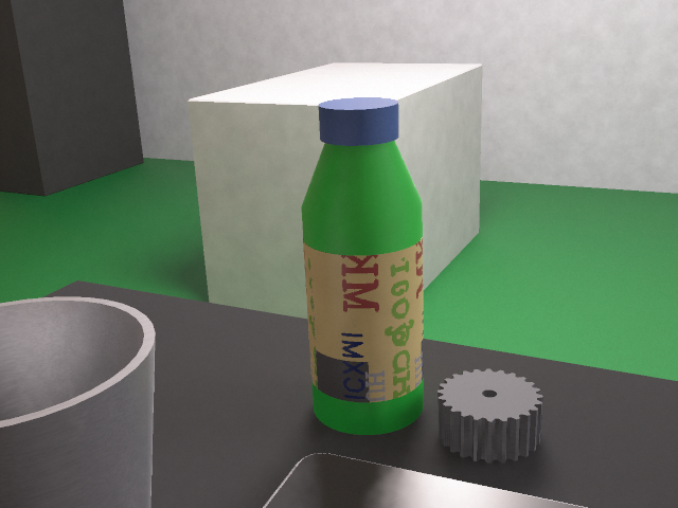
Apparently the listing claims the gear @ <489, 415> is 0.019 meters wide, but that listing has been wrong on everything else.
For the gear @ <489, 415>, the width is 0.039 meters.
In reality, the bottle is 0.045 meters wide.
